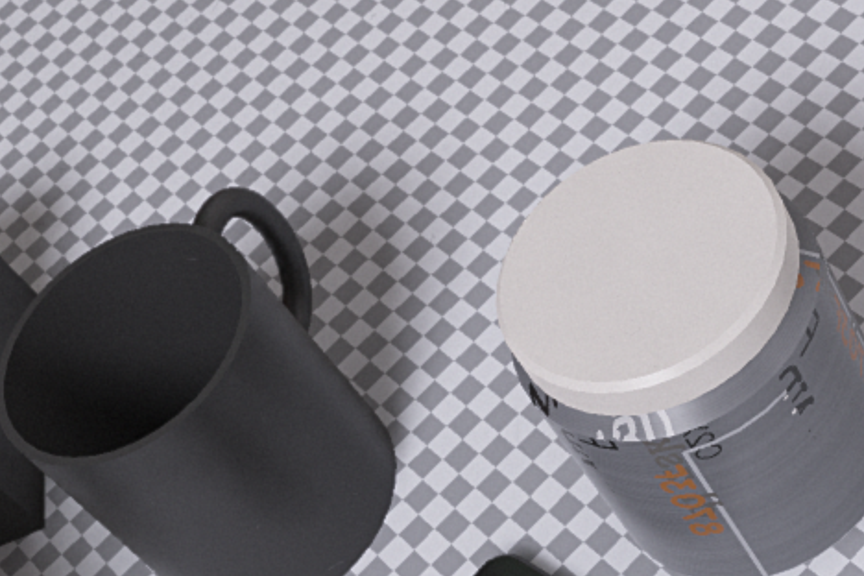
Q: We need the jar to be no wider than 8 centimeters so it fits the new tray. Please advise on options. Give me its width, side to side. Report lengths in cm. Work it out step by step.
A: Depth: about 56.4 cm
Edge pixels: (556, 433), (840, 291)
Apparent size = sqrt((840 - 556)^2 + (433 - 291)^2) = 318 px
Focal length: about 2130 px
Physical size = depth * apparent size / focal length = 56.4 * 318 / 2130 = 8.4 cm
